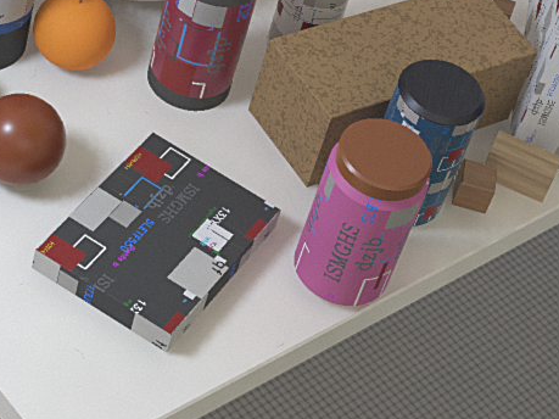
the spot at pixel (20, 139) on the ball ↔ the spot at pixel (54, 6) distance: 0.15 m
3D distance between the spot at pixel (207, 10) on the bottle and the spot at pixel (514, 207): 0.29 m
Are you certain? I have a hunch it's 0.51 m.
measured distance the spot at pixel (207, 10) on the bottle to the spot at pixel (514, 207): 0.29 m
